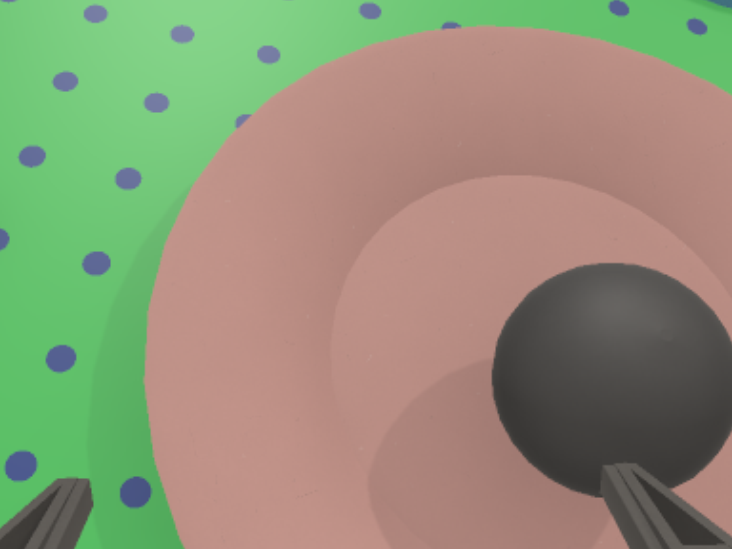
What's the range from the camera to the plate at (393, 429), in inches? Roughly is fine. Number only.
7
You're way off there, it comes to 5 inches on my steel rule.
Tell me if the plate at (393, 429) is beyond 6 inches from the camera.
no
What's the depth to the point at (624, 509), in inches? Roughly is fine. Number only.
4
